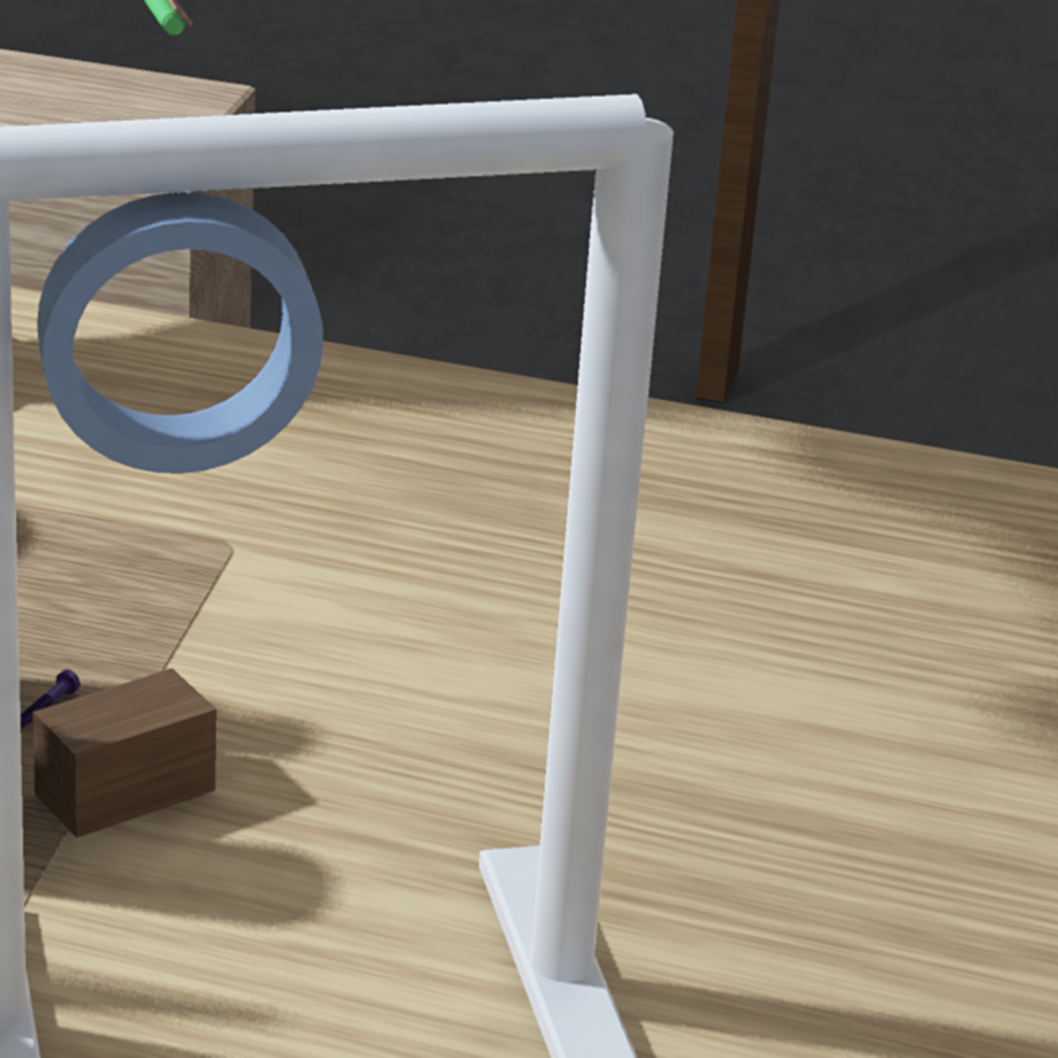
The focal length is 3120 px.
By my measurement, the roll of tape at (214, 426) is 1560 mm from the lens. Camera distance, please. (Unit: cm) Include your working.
Depth ~ 156.0 cm (from the question)
There's nothing to calculate: the depth is 156.0 cm.
